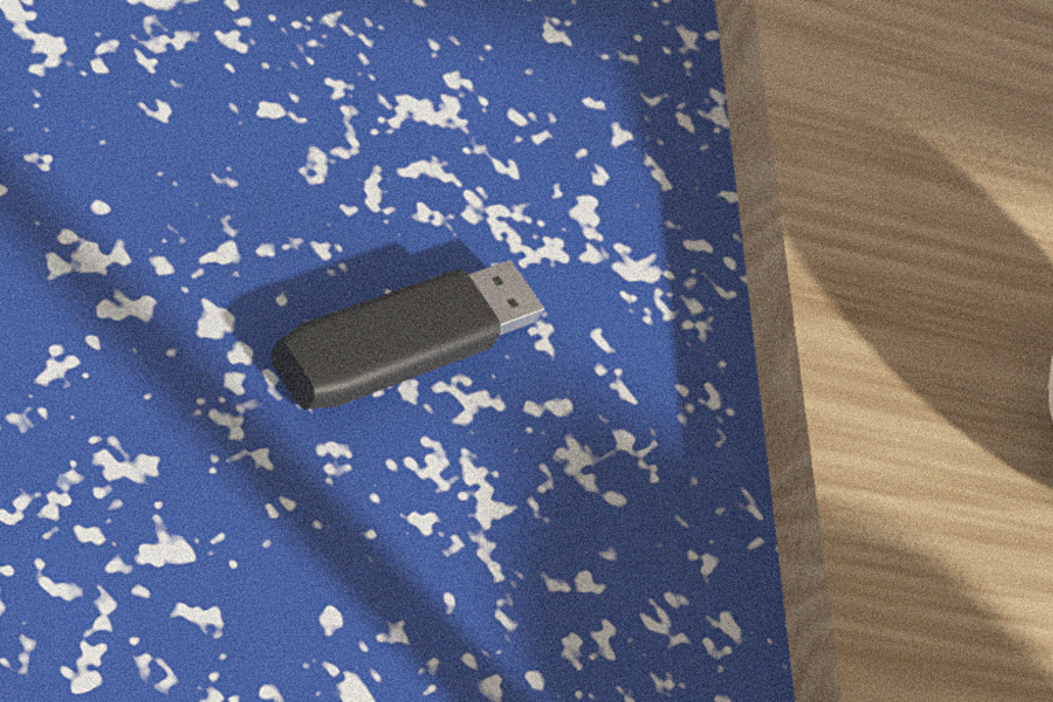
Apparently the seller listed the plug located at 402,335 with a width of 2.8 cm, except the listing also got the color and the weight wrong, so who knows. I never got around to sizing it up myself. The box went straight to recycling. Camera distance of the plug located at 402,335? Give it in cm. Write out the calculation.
True span ≈ 1.6 cm
Opposite edges: (391, 292), (422, 373)
Apparent span = √((422 - 391)² + (373 - 292)²) = 87 px
Focal length ≈ 2660 px
Depth = focal length · true span / apparent span = 2660 · 1.6 / 87 = 48.9 cm
